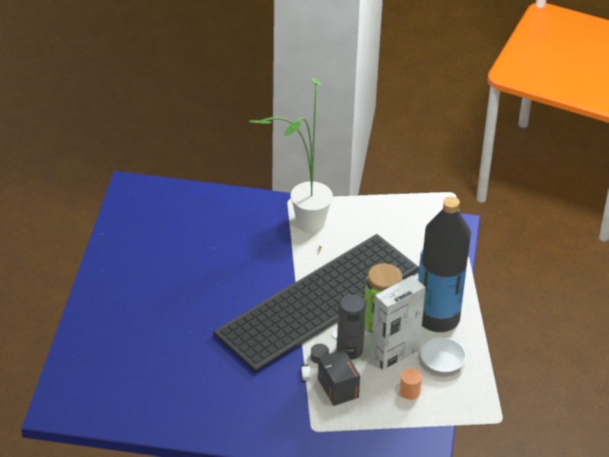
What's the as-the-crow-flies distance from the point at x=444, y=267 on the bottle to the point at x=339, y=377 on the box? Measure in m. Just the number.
0.29
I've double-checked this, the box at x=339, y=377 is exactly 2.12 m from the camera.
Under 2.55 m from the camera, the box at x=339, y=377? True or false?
true
